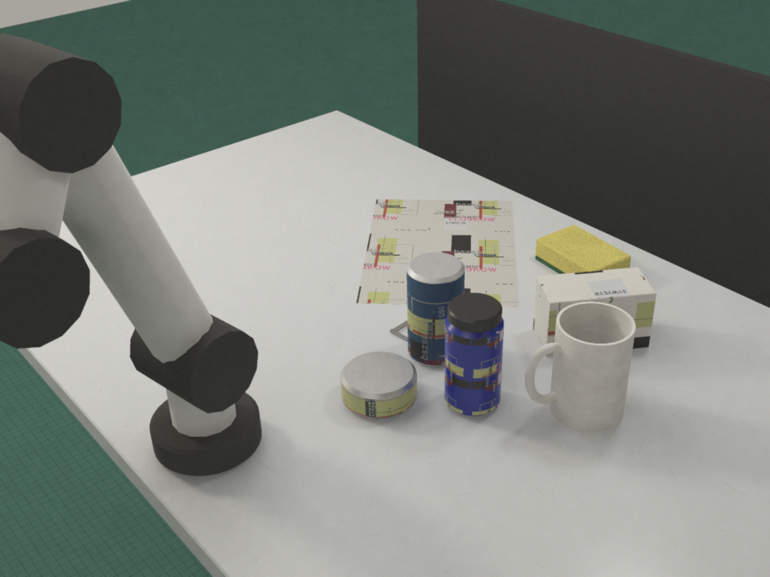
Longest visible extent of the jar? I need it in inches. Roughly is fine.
5
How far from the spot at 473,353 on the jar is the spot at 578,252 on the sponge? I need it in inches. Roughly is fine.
14
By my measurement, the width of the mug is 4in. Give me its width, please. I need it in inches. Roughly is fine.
4
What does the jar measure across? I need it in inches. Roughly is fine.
2
